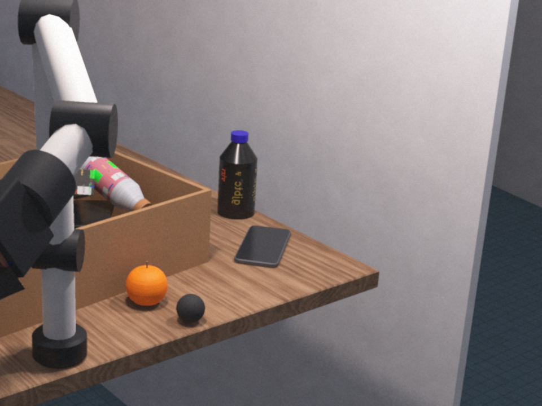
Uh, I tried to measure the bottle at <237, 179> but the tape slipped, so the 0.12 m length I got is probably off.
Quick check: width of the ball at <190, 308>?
0.04 m
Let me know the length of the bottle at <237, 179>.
0.15 m
